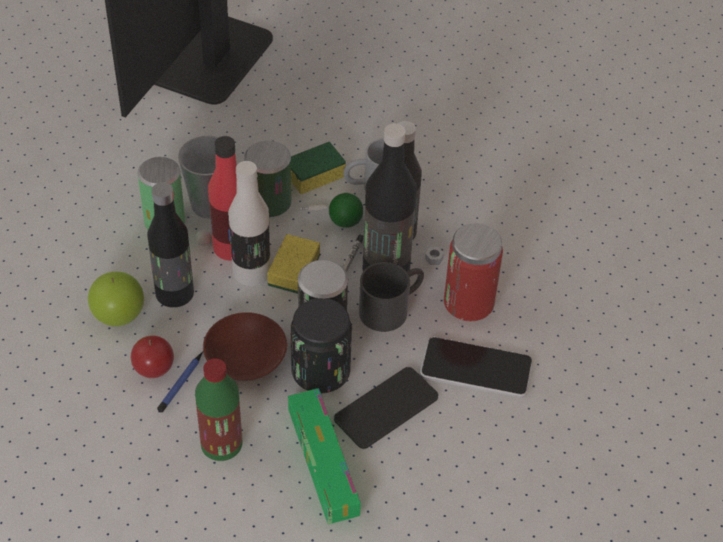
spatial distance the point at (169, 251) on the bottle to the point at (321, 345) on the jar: 0.9 ft
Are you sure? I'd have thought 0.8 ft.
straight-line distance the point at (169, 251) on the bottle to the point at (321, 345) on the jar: 0.9 ft
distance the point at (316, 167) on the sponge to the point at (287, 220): 0.3 ft
